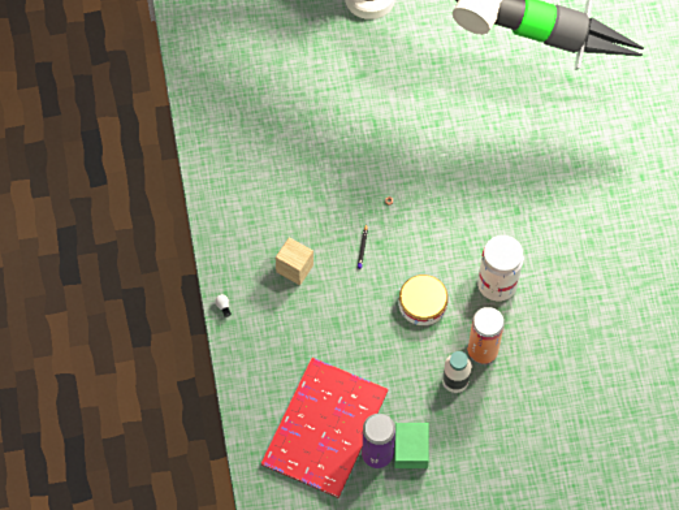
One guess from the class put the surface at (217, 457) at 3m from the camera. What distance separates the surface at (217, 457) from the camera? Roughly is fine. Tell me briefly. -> Somewhere near 4.2m.
